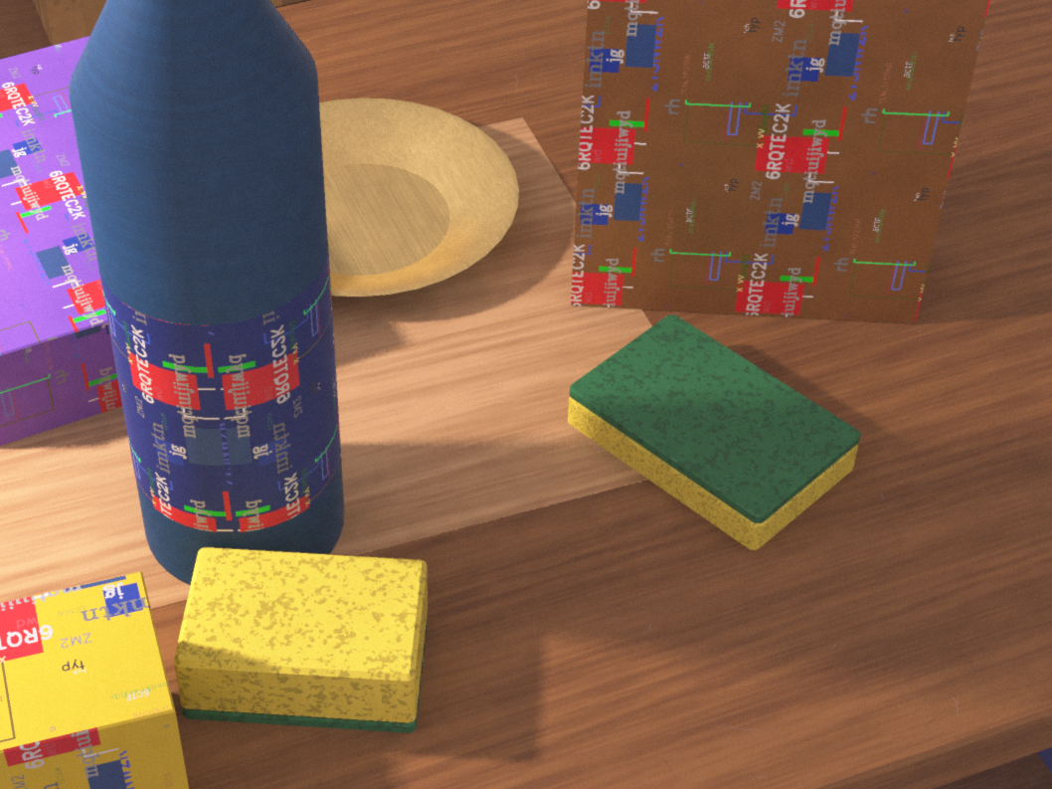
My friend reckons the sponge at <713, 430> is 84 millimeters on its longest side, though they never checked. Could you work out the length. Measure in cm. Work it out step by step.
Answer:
Depth ≈ 84.9 cm
Opposite edges: (611, 356), (816, 498)
Apparent size = √((816 − 611)² + (498 − 356)²) = 249 px
Focal length ≈ 1900 px
Real size = depth × apparent size / focal length = 84.9 × 249 / 1900 = 11.1 cm
